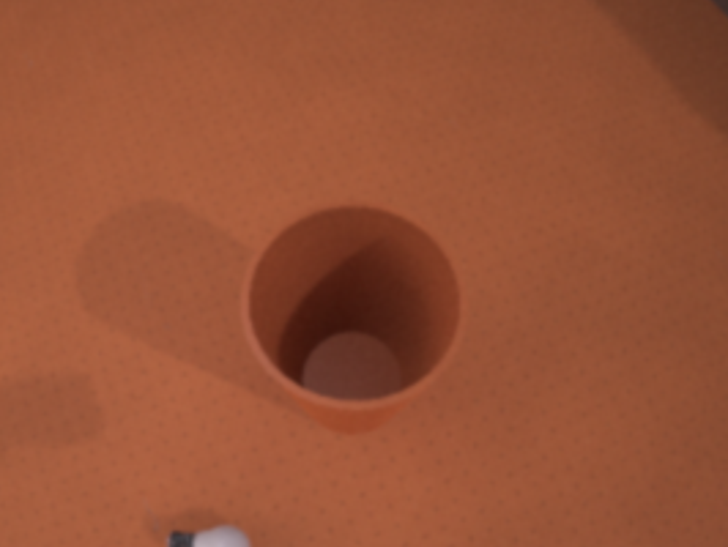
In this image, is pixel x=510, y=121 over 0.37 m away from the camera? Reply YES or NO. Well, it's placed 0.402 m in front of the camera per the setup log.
YES
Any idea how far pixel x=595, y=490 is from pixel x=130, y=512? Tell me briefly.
Pixel x=595, y=490 and pixel x=130, y=512 are 0.255 m apart.
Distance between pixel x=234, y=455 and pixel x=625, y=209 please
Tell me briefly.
The direct distance between pixel x=234, y=455 and pixel x=625, y=209 works out to 0.292 m.
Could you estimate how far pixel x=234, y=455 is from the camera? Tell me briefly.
Along the camera's viewing axis, pixel x=234, y=455 is 0.298 m out.
